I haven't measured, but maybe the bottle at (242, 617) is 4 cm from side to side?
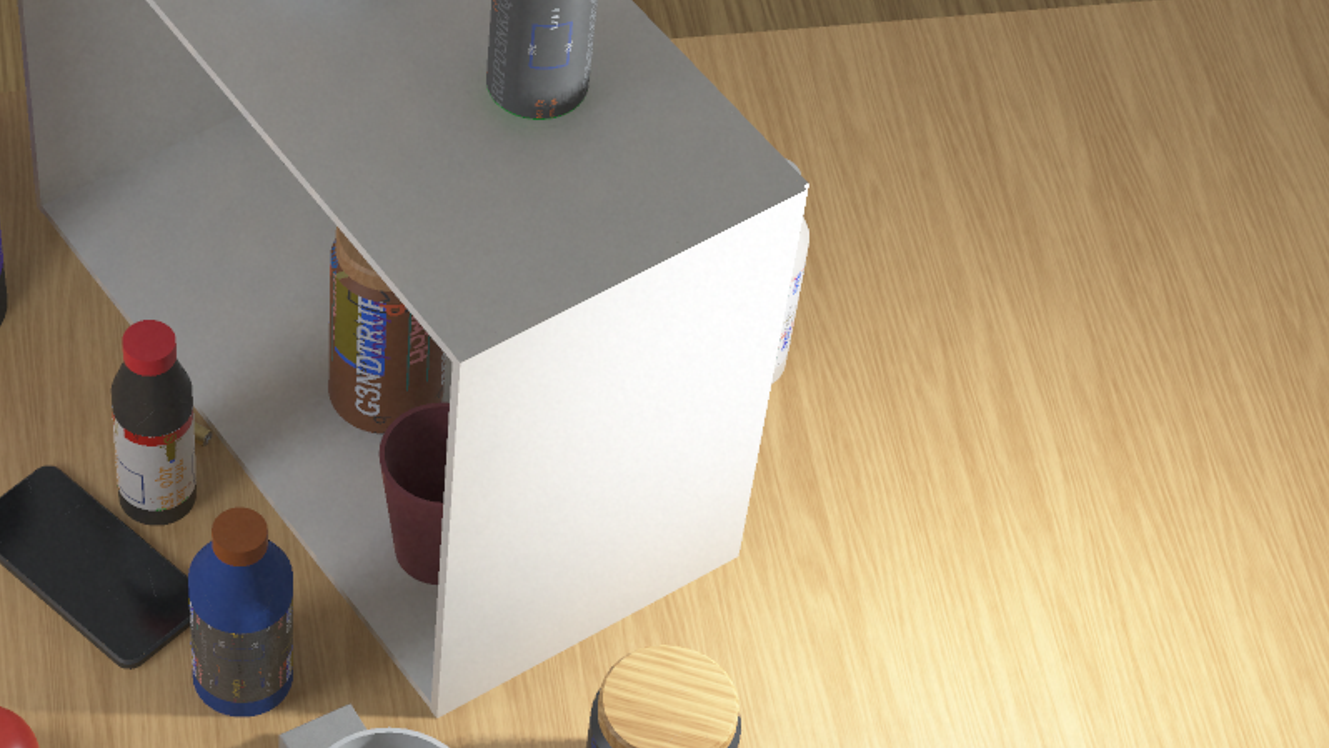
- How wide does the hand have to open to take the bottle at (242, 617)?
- 6 cm
